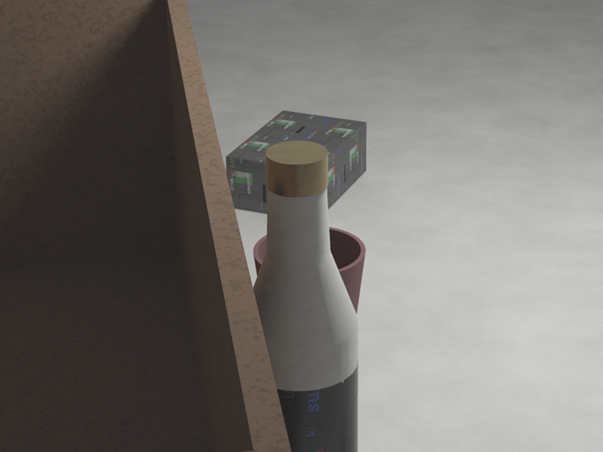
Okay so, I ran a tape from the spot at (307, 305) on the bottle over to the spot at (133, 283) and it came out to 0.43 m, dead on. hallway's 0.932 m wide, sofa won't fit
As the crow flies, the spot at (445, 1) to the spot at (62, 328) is 1.009 m.
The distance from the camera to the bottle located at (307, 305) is 0.741 m.
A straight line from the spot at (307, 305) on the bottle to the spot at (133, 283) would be 0.43 m long.
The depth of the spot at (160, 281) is 1.147 m.
